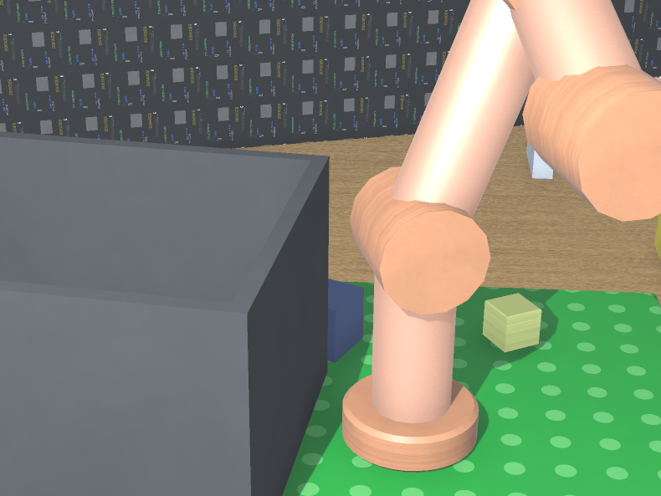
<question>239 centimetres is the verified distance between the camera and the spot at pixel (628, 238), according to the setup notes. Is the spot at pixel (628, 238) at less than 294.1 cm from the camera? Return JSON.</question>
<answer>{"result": true}</answer>
